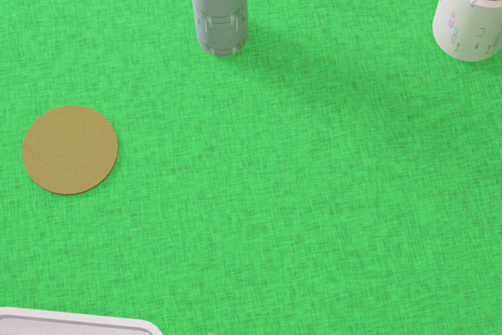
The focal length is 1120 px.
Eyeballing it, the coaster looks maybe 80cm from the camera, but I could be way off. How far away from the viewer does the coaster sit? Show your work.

True size ≈ 9.4 cm
Edge pixels: (25, 168), (115, 132)
Size in pixels = √((115 − 25)² + (168 − 132)²) = 97 px
Distance = focal length × true size ÷ size in pixels = 1120 × 9.4 ÷ 97 = 108.5 cm
